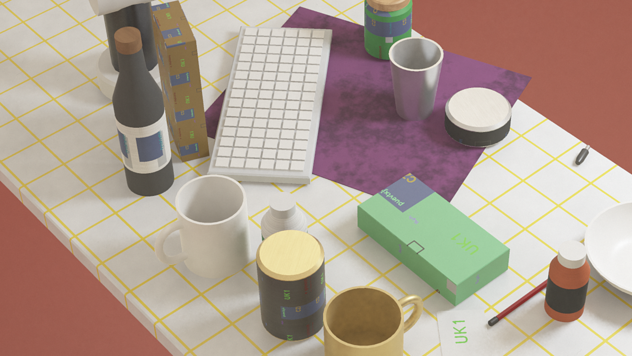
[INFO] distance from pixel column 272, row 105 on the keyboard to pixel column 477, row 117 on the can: 0.27 meters.
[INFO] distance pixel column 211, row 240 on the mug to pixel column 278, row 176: 0.18 meters.
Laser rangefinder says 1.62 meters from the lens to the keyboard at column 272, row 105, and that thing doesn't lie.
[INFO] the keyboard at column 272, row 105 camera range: 1.62 meters.
